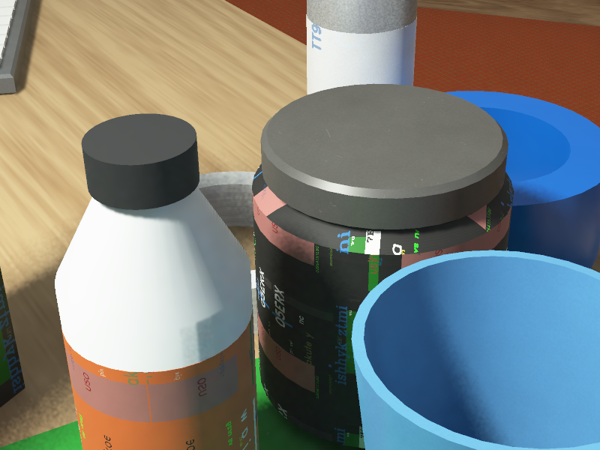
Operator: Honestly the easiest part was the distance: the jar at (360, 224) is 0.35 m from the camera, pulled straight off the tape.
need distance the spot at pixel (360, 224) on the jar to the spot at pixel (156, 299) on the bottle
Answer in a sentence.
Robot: The vector from the spot at pixel (360, 224) on the jar to the spot at pixel (156, 299) on the bottle has a length of 0.087 m.
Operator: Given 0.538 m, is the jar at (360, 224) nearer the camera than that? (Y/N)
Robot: Y
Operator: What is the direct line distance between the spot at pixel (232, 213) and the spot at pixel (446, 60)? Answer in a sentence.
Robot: Taking depth into account, the spot at pixel (232, 213) and the spot at pixel (446, 60) are 2.54 m apart.
